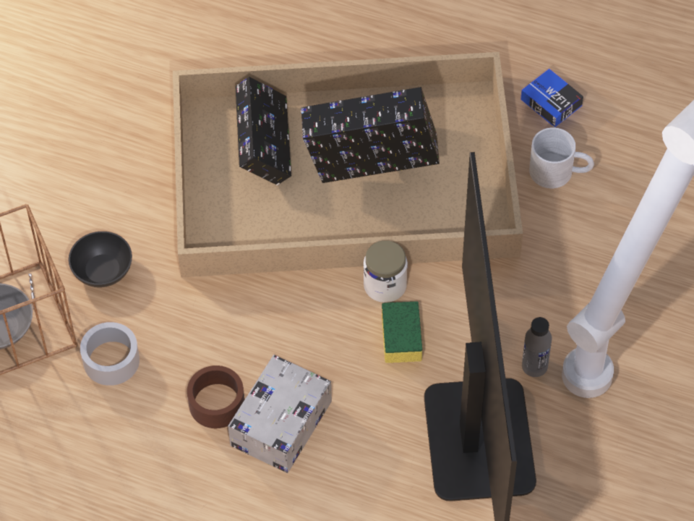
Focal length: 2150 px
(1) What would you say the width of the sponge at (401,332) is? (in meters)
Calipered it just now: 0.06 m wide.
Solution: 0.06 m wide.
